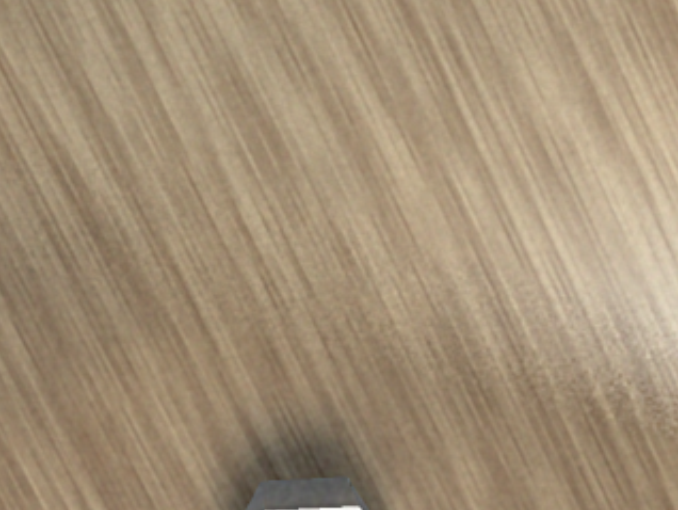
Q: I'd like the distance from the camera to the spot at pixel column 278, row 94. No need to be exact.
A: Approx. 9 inches
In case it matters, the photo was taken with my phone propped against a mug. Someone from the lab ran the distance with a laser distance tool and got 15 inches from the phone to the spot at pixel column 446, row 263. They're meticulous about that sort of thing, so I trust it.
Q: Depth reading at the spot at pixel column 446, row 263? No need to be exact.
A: 15 inches
